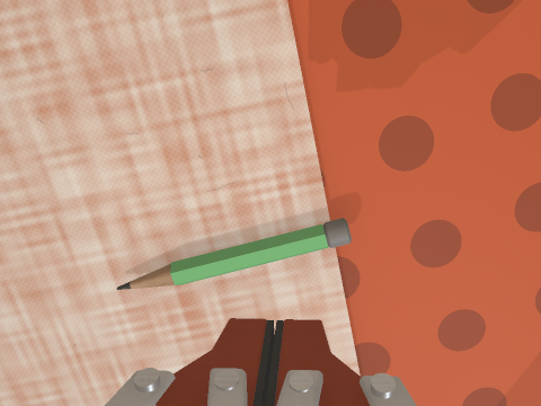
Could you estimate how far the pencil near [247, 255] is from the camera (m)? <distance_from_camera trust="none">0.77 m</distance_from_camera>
0.162
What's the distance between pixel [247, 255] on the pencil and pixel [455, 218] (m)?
0.081
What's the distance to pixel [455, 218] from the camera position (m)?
0.168
